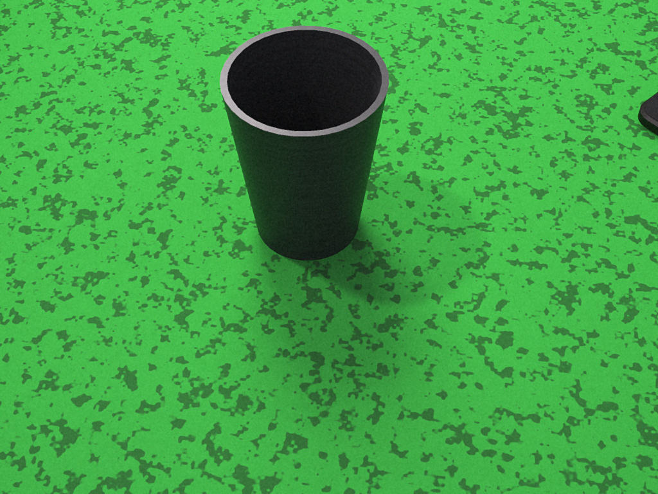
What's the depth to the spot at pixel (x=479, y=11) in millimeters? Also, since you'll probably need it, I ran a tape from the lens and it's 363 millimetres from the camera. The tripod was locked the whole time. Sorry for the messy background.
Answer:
363
